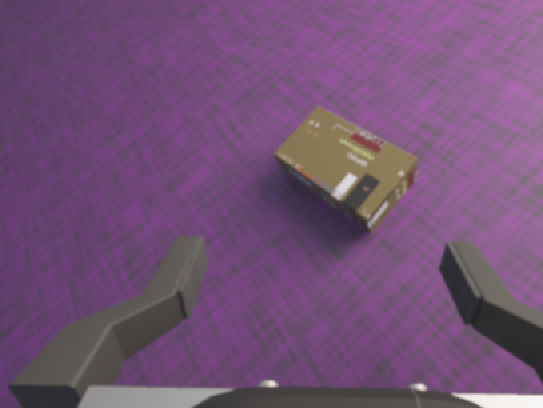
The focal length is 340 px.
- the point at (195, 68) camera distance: 33.2 centimeters.
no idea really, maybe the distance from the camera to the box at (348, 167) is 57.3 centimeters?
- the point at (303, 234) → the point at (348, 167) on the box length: 5.2 centimeters.
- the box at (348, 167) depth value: 19.4 centimeters.
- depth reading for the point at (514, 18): 21.9 centimeters.
